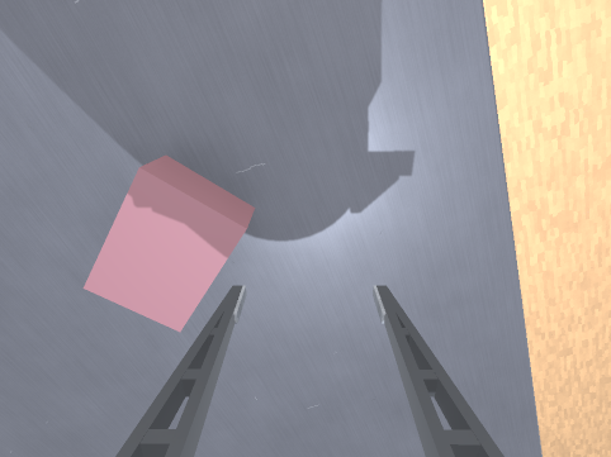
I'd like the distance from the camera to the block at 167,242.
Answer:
150 mm
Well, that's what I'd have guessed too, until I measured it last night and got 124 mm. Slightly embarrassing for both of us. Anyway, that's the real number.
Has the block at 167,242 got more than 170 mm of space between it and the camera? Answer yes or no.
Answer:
no
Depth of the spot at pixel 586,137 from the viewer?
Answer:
859 mm
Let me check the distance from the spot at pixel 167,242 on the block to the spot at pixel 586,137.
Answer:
1148 mm
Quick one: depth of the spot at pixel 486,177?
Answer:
140 mm
